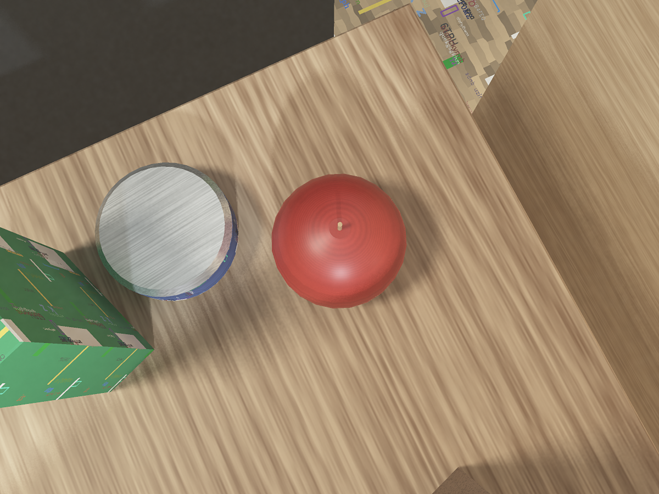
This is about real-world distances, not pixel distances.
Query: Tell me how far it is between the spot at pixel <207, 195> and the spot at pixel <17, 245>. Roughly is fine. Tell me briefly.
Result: 4 inches
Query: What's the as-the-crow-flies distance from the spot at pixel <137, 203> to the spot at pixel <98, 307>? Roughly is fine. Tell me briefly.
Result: Around 3 inches.
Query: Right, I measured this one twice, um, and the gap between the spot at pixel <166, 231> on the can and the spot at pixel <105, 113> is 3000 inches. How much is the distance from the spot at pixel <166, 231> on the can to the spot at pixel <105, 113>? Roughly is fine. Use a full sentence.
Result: About 14 inches, going by the photo. Is 3000 inches a typo?
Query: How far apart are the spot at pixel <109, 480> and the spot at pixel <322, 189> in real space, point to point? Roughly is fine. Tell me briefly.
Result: My estimate is 9 inches.
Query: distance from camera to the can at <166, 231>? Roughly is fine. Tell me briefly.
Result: Depth: 15 inches.
